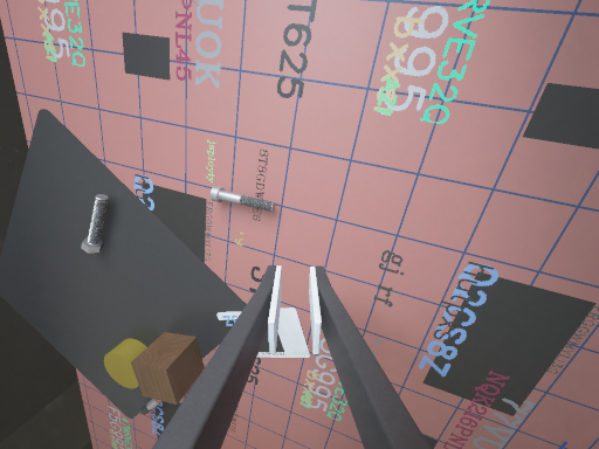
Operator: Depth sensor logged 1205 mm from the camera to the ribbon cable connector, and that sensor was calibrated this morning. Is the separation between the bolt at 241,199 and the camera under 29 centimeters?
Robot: yes
